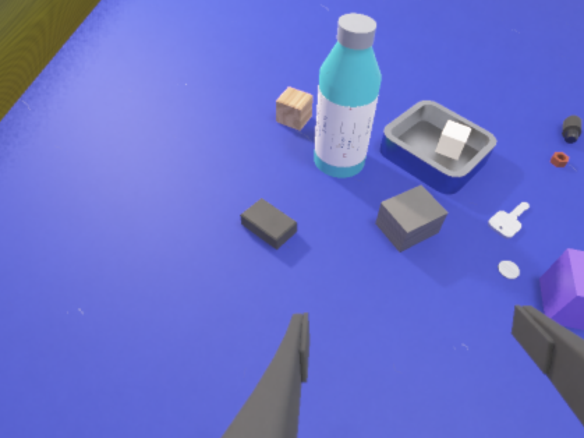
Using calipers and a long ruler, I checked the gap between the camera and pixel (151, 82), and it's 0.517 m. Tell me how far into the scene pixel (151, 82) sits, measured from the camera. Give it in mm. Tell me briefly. It's 517 millimeters.
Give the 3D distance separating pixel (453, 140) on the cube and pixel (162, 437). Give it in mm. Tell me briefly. It comes to 373 millimeters.
